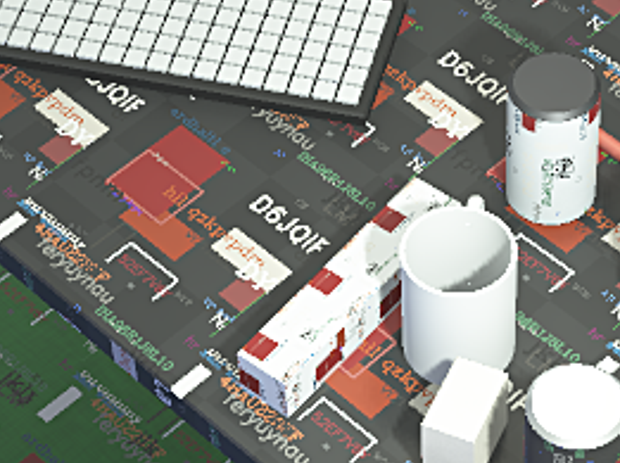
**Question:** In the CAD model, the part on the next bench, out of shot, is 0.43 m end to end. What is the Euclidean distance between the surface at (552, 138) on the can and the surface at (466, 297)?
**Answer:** Somewhere around 0.15 m.

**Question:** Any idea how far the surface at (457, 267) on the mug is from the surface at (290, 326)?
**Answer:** I get 0.13 m.

